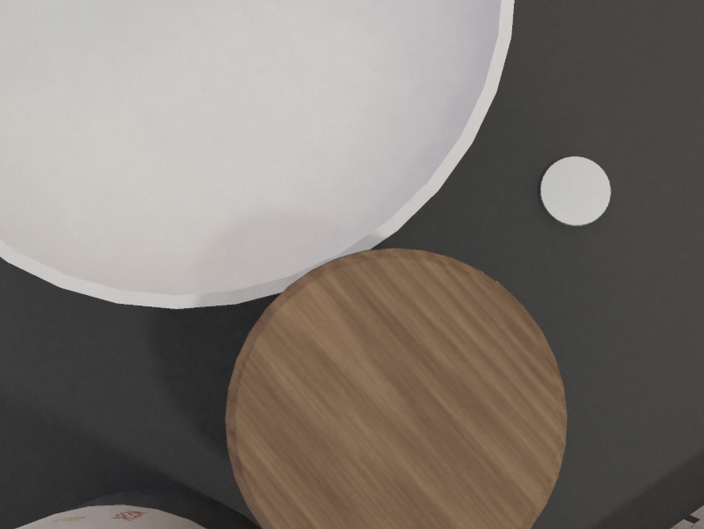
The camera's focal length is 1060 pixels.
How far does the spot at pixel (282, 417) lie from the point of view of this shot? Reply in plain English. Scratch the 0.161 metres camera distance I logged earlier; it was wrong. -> The z-distance from the camera to the spot at pixel (282, 417) is 0.182 metres.
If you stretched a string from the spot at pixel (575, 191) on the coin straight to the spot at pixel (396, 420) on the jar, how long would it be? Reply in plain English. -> Measured point to point, the spot at pixel (575, 191) on the coin and the spot at pixel (396, 420) on the jar are 0.122 metres apart.
